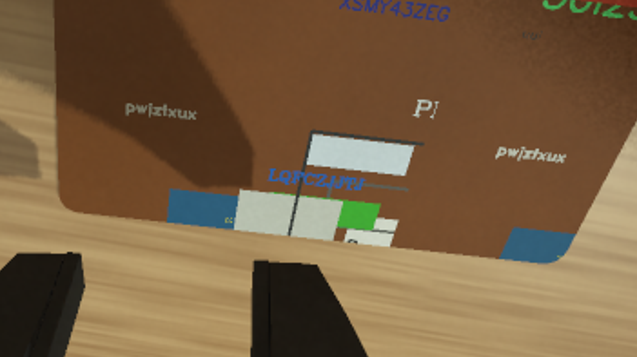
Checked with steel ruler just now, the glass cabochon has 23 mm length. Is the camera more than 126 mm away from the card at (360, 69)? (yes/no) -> No
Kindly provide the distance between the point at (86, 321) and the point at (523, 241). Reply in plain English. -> The distance is about 80 mm.
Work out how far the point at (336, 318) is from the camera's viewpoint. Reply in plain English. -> It's 94 mm away.
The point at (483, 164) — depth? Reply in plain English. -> That's 118 mm.
